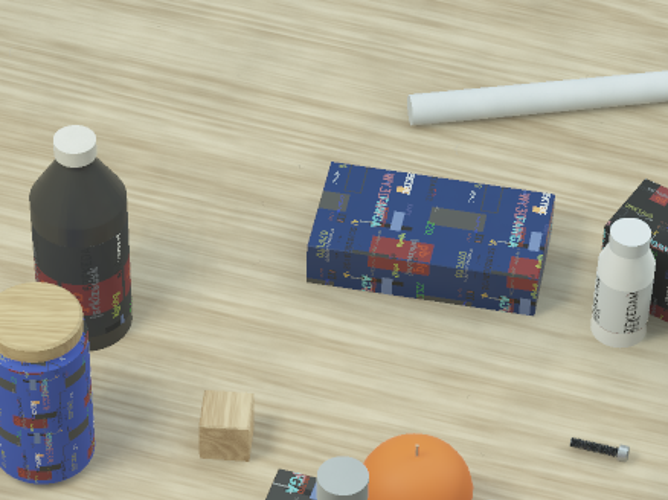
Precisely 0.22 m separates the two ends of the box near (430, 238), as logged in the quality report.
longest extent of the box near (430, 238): 0.22 m
